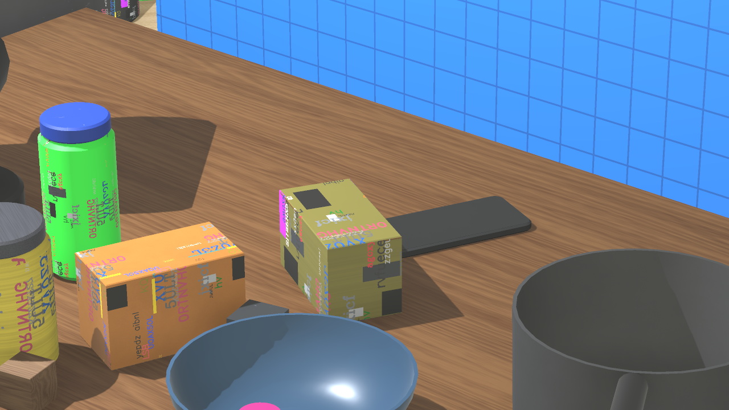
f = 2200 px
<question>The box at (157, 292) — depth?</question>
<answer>179 centimeters.</answer>
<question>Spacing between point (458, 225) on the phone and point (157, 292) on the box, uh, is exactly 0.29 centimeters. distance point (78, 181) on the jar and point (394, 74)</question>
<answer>65 centimeters.</answer>
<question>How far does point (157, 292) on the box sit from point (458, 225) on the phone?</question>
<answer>It looks closer to 35 centimeters, so I'd double-check that 0.29 centimeters.</answer>
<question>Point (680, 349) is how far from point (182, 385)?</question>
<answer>40 centimeters.</answer>
